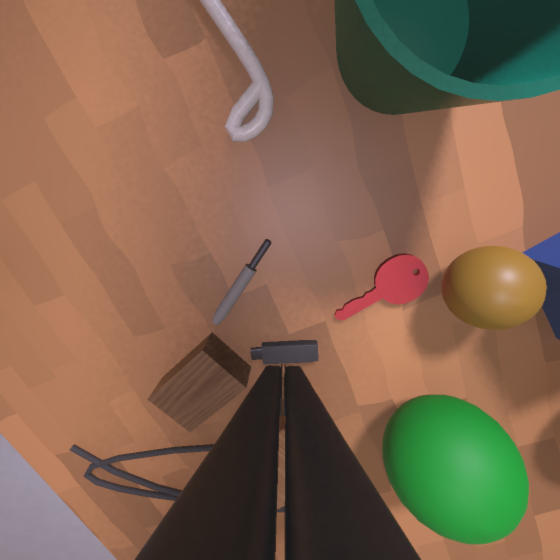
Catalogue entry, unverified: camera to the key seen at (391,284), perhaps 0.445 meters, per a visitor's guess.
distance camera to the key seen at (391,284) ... 0.154 meters
